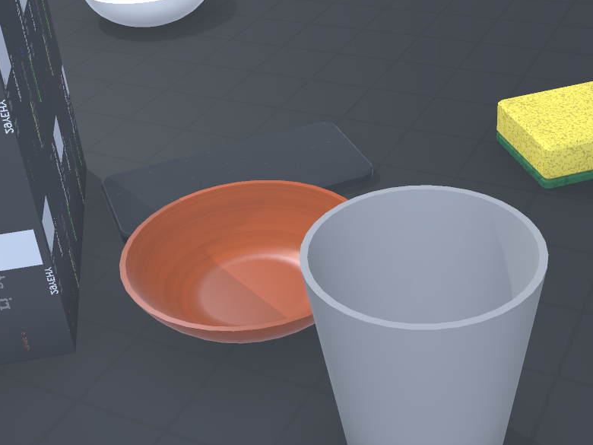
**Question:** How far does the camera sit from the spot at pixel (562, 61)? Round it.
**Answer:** 70 centimetres

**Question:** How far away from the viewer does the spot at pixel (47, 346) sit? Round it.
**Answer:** 47 centimetres

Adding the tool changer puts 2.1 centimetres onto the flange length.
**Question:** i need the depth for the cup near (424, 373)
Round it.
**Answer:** 32 centimetres

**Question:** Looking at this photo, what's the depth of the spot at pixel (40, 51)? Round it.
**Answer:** 51 centimetres

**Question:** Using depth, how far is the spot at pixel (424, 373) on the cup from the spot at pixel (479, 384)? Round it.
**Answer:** 2 centimetres

